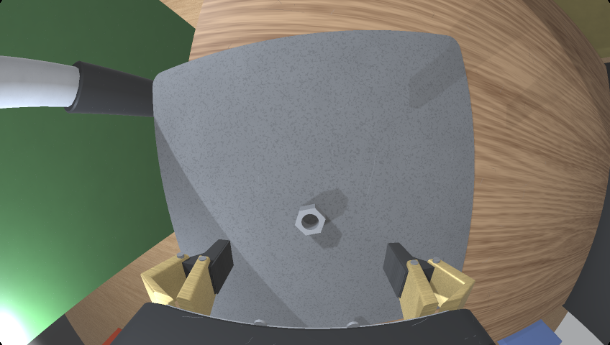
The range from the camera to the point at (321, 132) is 20cm.
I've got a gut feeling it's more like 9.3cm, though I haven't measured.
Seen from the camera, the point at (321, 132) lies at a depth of 20cm.
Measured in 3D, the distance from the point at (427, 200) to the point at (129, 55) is 70.5cm.
